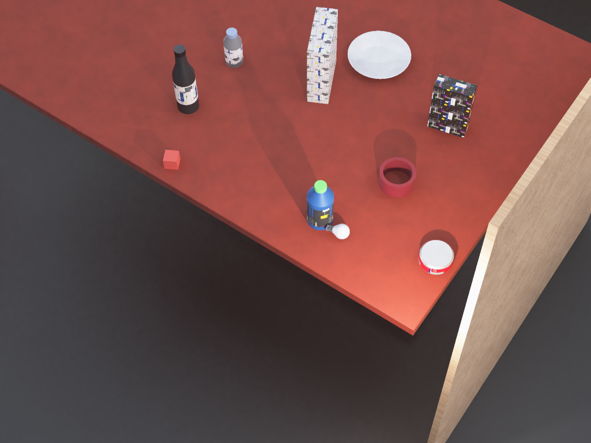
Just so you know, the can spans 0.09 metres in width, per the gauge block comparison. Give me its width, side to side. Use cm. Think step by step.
True size = 9.0 cm (as stated)
No estimate is needed, so the answer is 9.0 cm.
